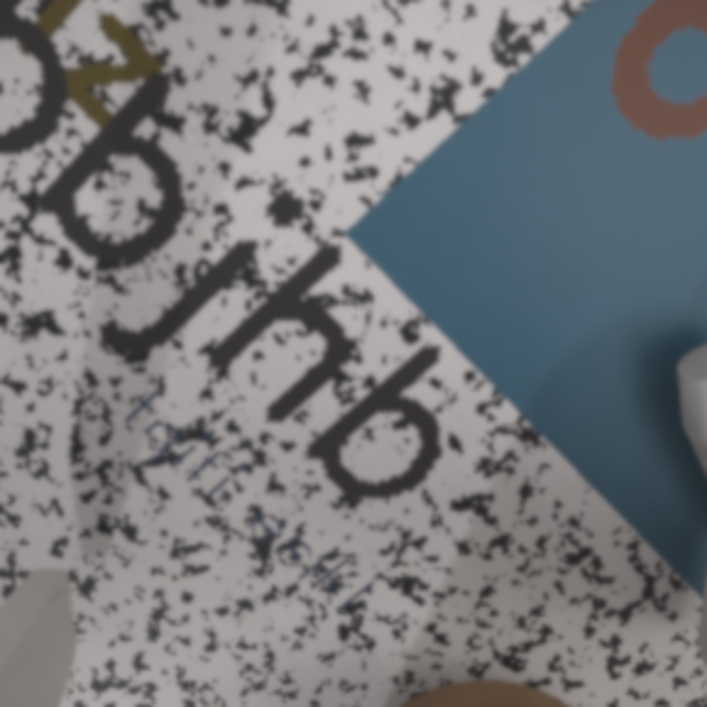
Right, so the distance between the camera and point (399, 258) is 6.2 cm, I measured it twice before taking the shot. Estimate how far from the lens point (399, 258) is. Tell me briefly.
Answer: Using the given value, 6.2 cm.
